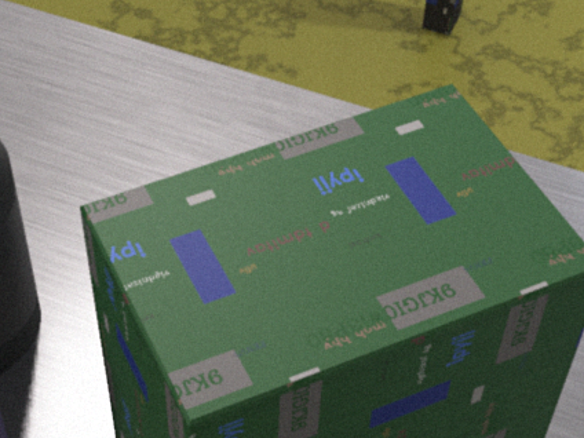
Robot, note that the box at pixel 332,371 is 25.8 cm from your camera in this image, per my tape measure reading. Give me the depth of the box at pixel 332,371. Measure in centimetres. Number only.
25.8
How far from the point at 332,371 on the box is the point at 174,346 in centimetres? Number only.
3.4
